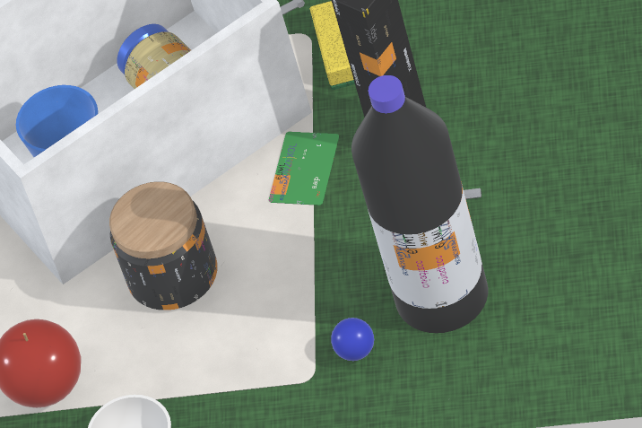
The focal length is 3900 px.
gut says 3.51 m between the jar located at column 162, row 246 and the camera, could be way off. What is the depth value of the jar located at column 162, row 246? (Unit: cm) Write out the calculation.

Physical span ≈ 8.7 cm
Edges: (119, 261), (206, 229)
Span in pixels = √((206 − 119)² + (261 − 229)²) = 93 px
Depth = focal length × physical span ÷ span in pixels = 3900 × 8.7 ÷ 93 = 364.8 cm
